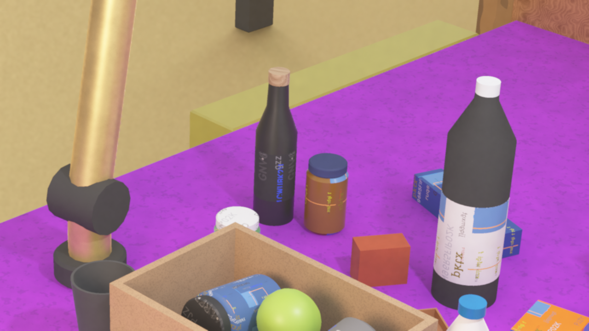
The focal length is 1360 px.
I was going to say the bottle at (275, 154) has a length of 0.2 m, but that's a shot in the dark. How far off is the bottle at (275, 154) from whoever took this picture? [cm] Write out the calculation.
Physical size ~ 23.6 cm
Opposite edges: (273, 226), (279, 67)
Size in the image = sqrt((279 - 273)**2 + (226 - 67)**2) = 159 px
Depth = focal length * physical size / size in the image = 1360 * 23.6 / 159 = 201.9 cm
